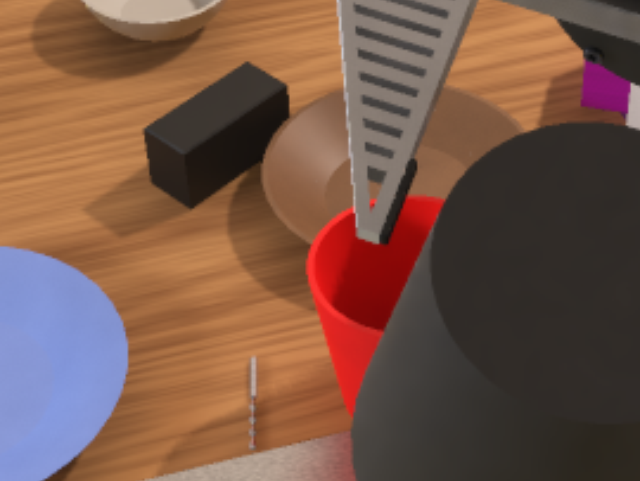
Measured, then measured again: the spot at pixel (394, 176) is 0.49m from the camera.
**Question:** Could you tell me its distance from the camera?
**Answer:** 0.49m

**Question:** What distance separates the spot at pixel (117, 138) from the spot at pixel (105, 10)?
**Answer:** 0.143m

